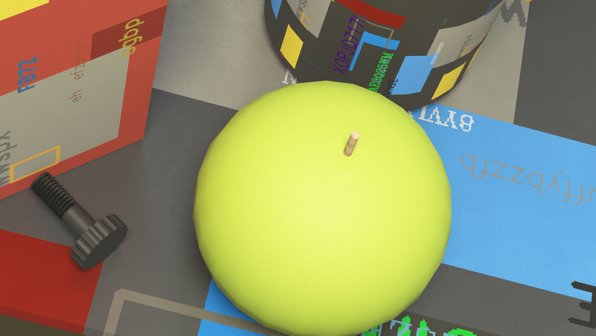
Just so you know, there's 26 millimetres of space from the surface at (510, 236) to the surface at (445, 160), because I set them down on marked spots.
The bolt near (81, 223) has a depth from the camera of 327 millimetres.
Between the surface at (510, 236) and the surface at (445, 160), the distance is 26 millimetres.
